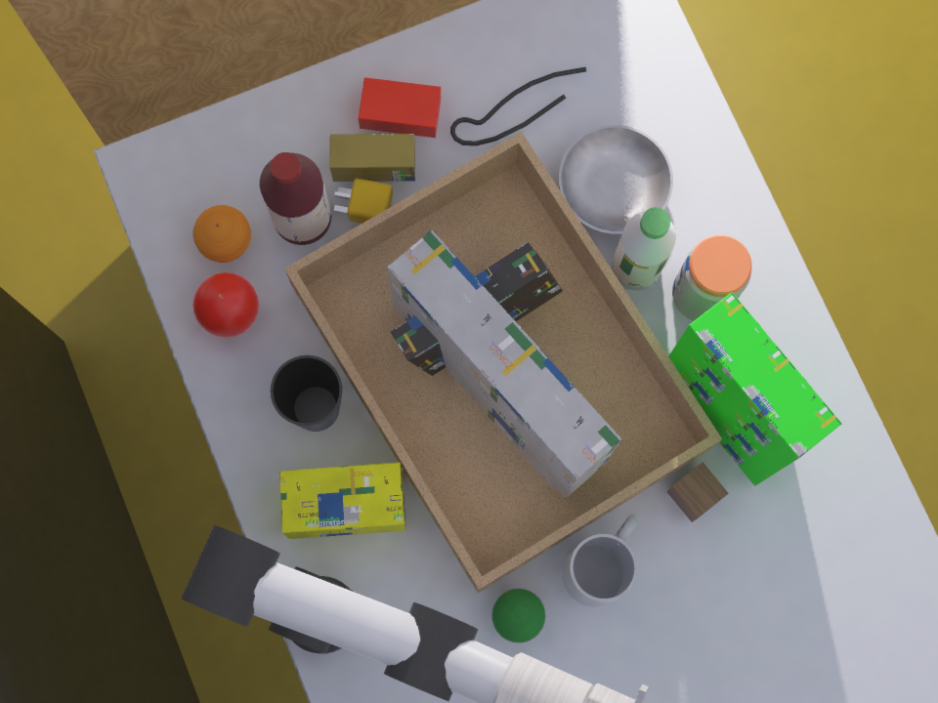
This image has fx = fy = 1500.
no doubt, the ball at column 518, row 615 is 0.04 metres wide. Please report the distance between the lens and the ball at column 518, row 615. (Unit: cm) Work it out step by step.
True size ≈ 4.0 cm (your figure)
Opposite edges: (500, 596), (537, 634)
Size in pixels = √((537 − 500)² + (634 − 596)²) = 53 px
Distance from the camera = focal length × true size ÷ size in pixels = 1500 × 4.0 ÷ 53 = 113.2 cm
